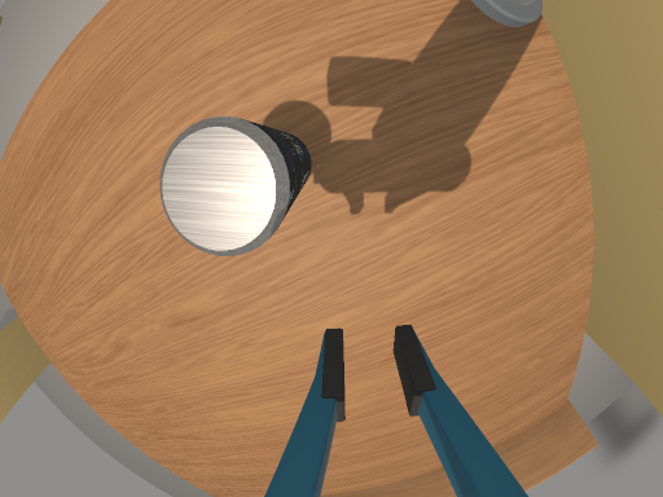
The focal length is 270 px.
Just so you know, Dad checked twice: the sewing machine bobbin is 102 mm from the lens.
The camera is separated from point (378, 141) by 207 mm.
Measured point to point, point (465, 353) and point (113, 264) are 434 mm apart.
